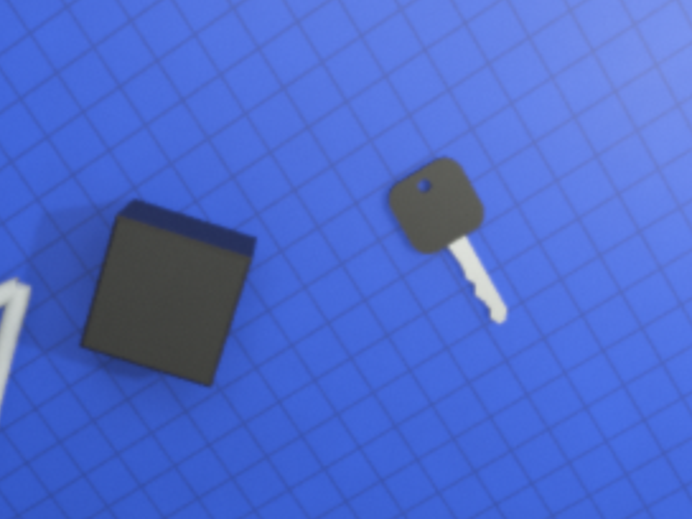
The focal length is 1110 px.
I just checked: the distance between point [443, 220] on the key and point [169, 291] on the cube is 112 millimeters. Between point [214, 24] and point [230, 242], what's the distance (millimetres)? From point [214, 24] to point [230, 242] it is 83 millimeters.
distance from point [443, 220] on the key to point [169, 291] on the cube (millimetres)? The vector from point [443, 220] on the key to point [169, 291] on the cube has a length of 112 millimeters.
